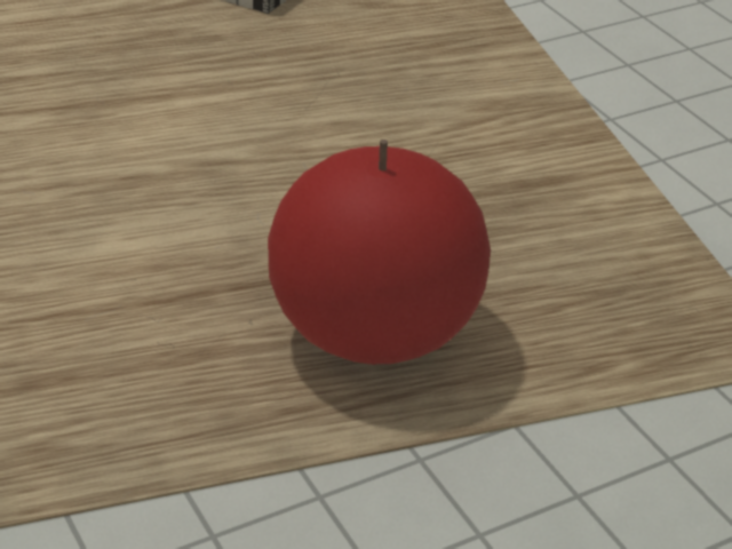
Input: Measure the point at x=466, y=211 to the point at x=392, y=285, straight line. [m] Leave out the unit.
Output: 0.037
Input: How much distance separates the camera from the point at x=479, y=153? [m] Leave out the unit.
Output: 0.595
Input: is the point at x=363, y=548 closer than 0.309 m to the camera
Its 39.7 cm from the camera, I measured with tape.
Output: No
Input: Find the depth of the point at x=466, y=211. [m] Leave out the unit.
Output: 0.431
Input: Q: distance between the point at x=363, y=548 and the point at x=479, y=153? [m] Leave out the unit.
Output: 0.203
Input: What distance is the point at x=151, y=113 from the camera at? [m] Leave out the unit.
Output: 0.57
